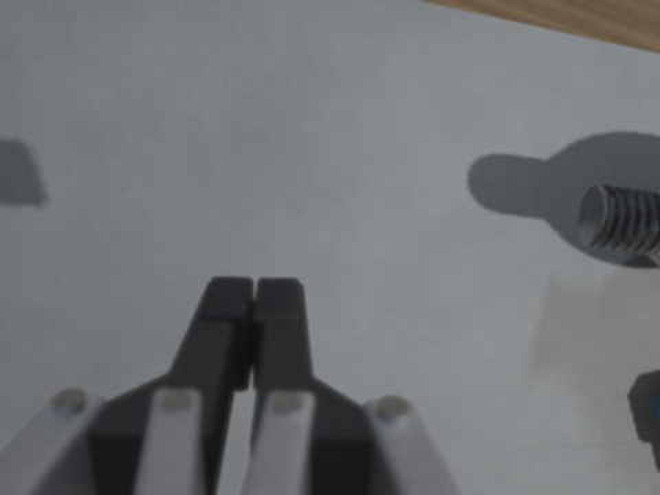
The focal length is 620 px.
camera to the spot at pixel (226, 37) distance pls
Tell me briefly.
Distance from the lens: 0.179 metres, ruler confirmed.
The stated value is 0.179 metres.

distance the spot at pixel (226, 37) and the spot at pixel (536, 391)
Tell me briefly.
0.144 metres

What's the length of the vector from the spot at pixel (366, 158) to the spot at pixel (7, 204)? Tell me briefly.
0.115 metres

